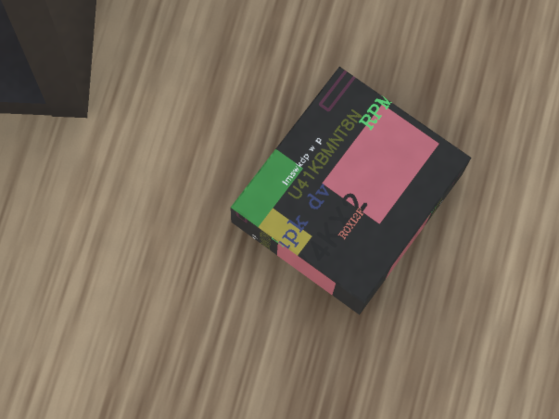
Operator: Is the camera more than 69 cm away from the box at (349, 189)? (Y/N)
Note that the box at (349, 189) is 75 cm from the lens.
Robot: Y
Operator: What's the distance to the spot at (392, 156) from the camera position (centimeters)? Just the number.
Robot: 75.5
